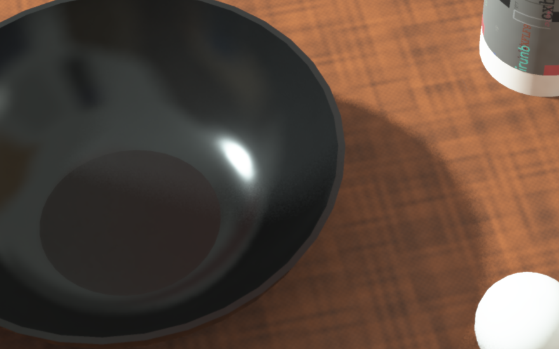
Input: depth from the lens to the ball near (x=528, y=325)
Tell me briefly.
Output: The ball near (x=528, y=325) is at a depth of 0.605 m.
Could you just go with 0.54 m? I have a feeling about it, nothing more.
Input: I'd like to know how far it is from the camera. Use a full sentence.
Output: Seen from the camera, the ball near (x=528, y=325) lies at a depth of 0.605 m.
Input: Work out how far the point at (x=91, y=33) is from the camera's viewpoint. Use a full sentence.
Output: The camera is separated from the point at (x=91, y=33) by 0.711 m.
